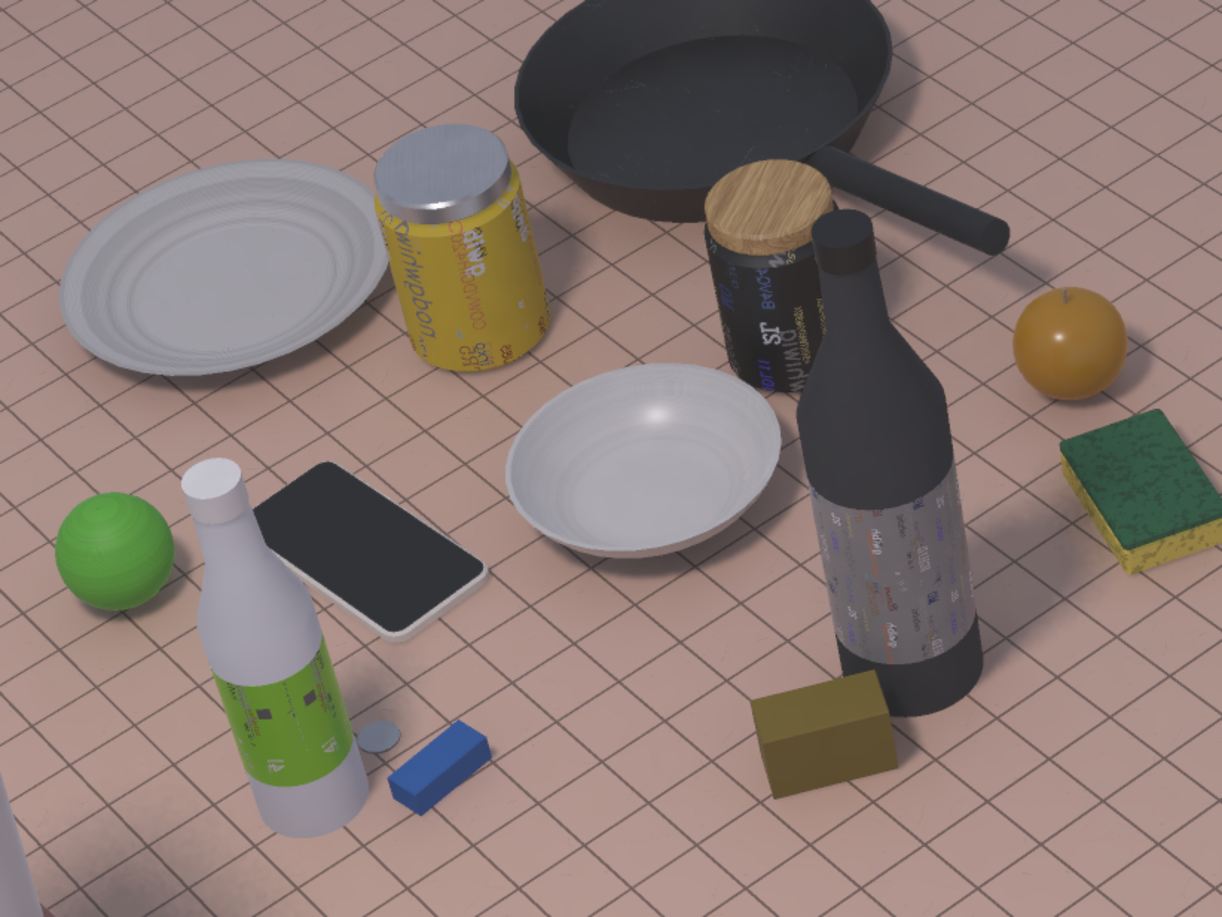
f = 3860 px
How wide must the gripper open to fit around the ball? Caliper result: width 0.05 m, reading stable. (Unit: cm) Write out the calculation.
Real size = 5.0 cm, as given
So the width is 5.0 cm.
